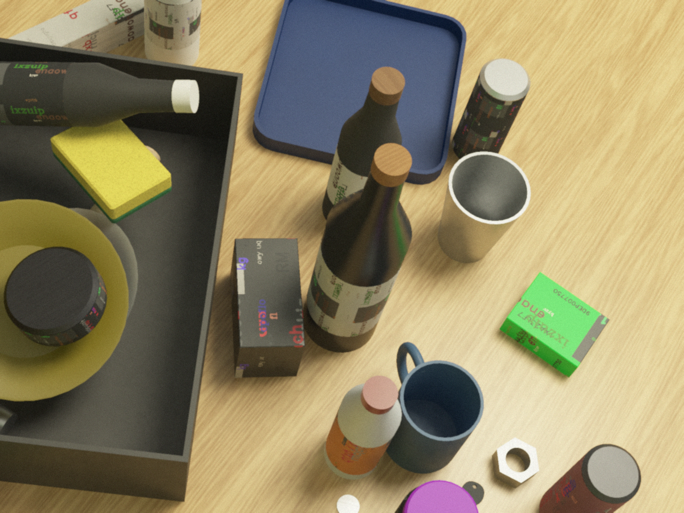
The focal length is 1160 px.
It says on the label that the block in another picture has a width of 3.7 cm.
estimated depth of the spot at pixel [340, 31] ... 133.8 cm
